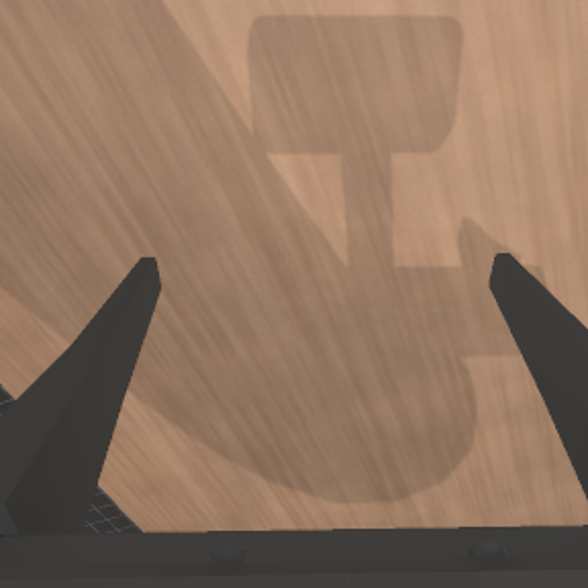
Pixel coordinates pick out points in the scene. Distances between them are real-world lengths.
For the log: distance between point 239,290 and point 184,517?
6.5 inches
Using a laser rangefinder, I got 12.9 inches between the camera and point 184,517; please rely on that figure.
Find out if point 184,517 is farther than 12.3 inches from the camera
yes
